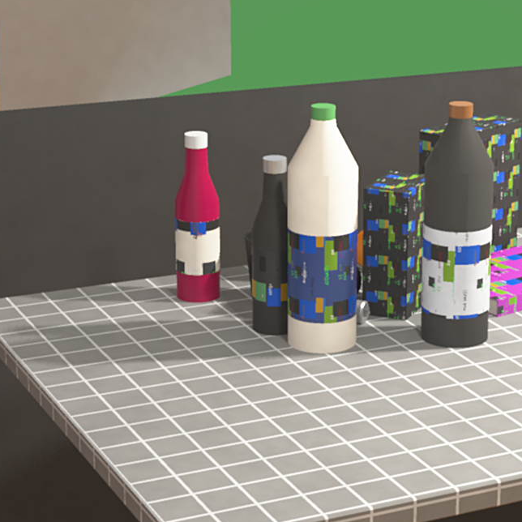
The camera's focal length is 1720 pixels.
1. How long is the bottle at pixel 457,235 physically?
32 centimetres
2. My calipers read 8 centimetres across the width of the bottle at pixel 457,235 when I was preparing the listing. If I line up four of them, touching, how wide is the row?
32 centimetres
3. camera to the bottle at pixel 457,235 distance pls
201 centimetres
